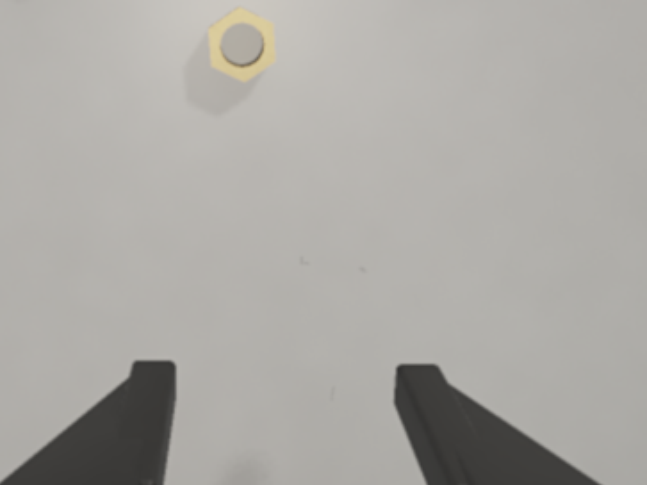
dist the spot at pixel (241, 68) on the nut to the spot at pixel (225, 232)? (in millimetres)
38
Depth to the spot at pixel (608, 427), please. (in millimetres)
182
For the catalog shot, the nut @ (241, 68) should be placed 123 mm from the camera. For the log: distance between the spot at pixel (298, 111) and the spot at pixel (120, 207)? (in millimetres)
44
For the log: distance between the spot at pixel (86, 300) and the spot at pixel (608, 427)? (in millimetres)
127
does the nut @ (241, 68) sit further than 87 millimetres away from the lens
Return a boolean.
True
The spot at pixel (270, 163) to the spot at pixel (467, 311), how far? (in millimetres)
57
